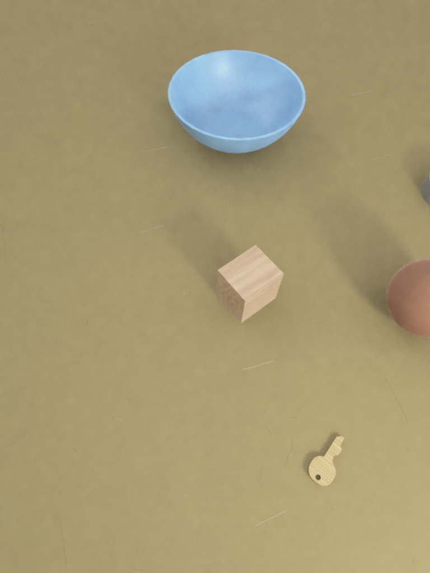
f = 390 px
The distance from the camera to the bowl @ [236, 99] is 48.4 cm.
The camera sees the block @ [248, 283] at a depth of 32.1 cm.
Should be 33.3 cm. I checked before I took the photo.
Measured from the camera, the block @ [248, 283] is 33.3 cm away.
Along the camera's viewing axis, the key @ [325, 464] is 30.9 cm out.
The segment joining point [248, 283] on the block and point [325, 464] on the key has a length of 15.5 cm.
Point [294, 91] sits 45.9 cm from the camera.
